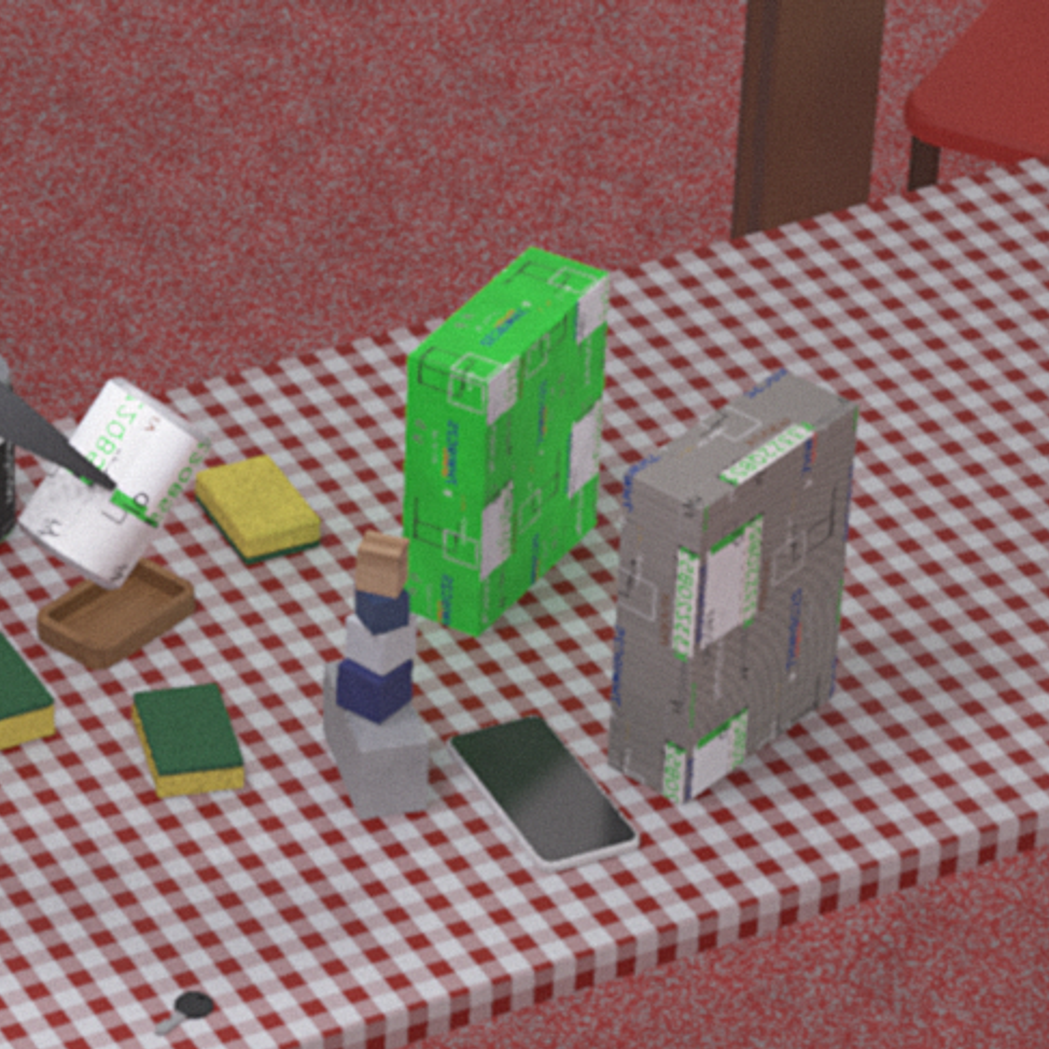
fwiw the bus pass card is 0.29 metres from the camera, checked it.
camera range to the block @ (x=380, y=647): 3.83 metres
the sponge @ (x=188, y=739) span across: 0.06 metres
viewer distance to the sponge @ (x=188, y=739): 3.9 metres
